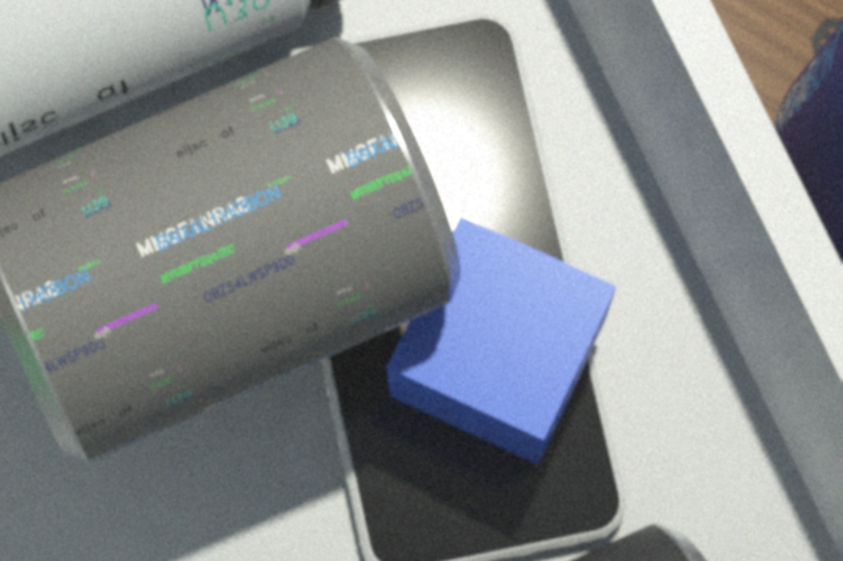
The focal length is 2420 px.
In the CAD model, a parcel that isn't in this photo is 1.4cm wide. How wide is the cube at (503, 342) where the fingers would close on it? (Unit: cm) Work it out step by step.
Depth ≈ 63.3 cm
Opposite edges: (435, 309), (578, 375)
Apparent size = sqrt((578 - 435)^2 + (375 - 309)^2) = 157 px
Real size = depth * apparent size / focal length = 63.3 * 157 / 2420 = 4.1 cm
